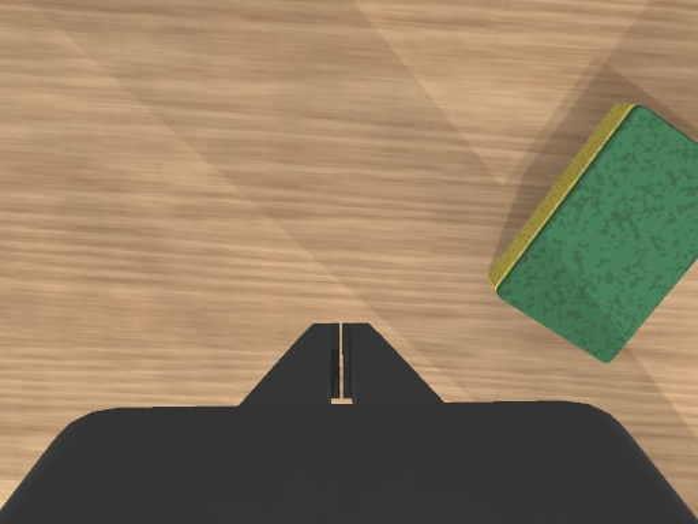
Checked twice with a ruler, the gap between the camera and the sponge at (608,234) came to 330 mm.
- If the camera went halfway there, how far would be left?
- 165 mm.
